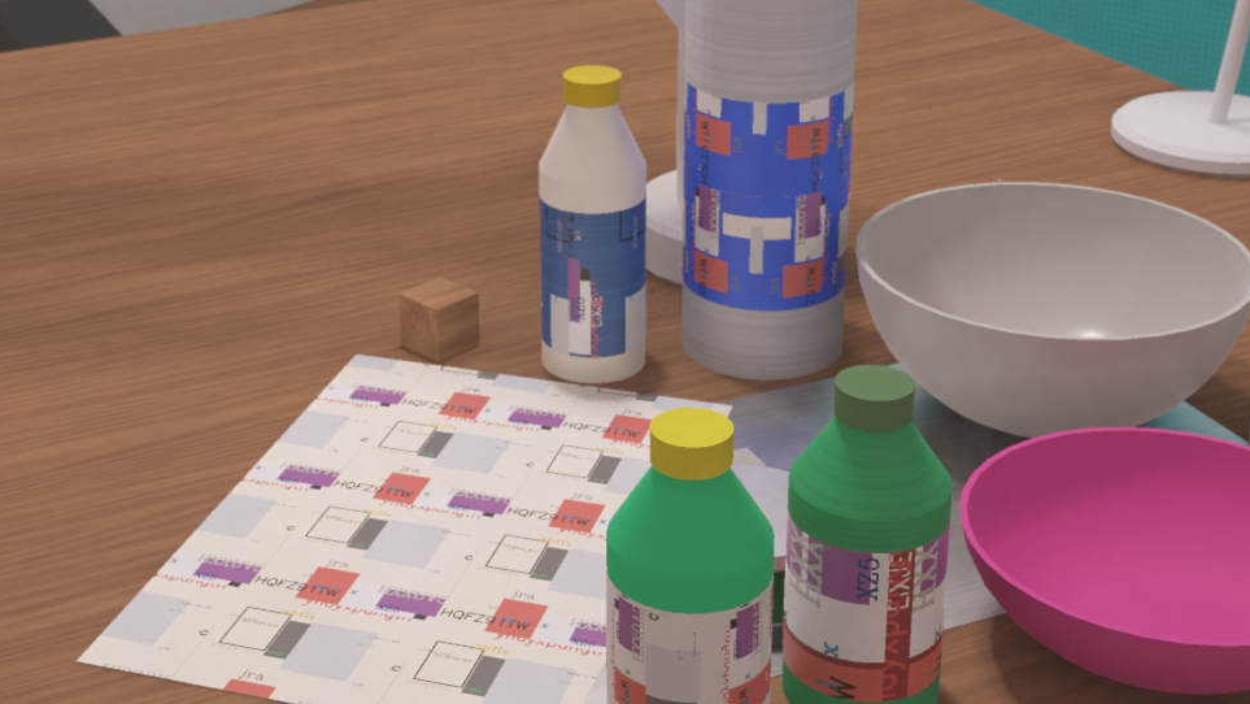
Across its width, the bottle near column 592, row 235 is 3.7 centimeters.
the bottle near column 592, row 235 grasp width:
3.7 centimeters
